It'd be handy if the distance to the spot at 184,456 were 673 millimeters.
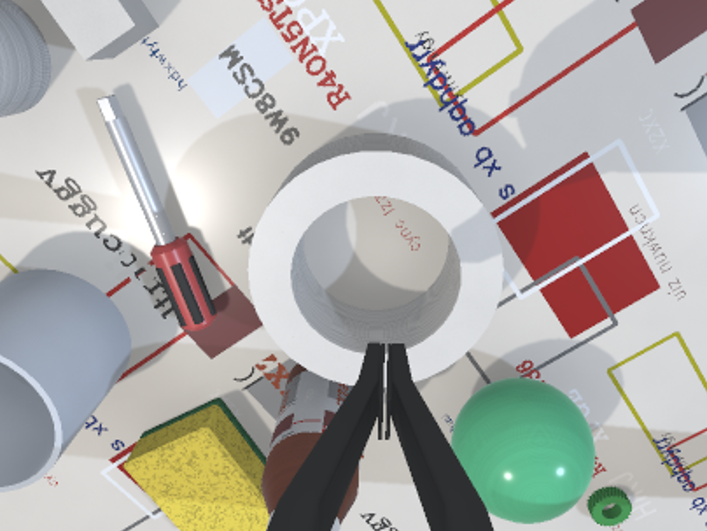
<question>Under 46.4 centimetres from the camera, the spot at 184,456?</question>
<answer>yes</answer>
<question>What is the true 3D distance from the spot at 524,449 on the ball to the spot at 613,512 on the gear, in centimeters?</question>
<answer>~14.5 centimetres</answer>
